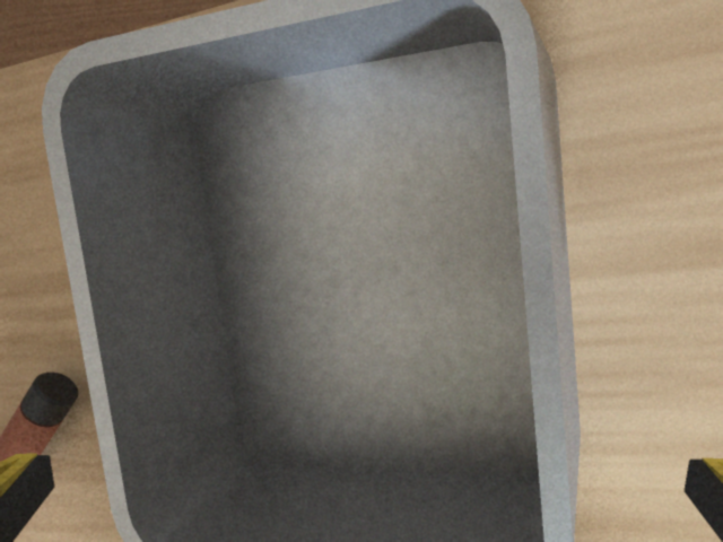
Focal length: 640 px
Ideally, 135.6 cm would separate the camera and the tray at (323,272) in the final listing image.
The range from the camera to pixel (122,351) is 14.2 cm.
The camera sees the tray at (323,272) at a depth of 16.7 cm.
